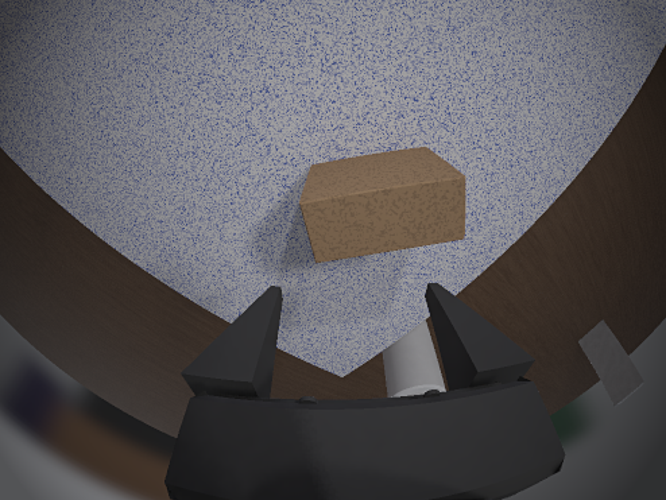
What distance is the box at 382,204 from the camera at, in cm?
15 cm

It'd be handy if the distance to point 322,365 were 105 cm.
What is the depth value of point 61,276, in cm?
145 cm

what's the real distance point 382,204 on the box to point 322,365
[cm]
27 cm

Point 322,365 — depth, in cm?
35 cm

